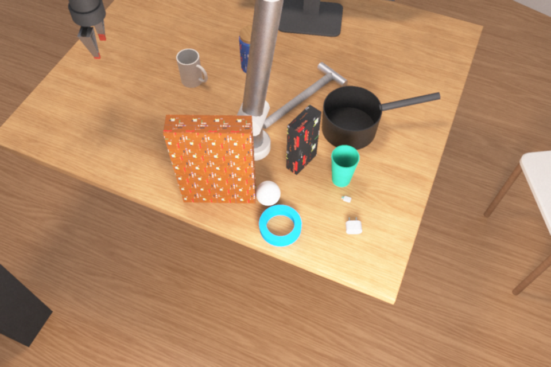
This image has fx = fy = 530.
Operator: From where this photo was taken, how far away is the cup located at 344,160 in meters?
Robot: 1.46 m, roughly.
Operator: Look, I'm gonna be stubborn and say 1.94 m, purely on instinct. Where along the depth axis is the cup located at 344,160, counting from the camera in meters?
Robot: It's 1.46 m away.
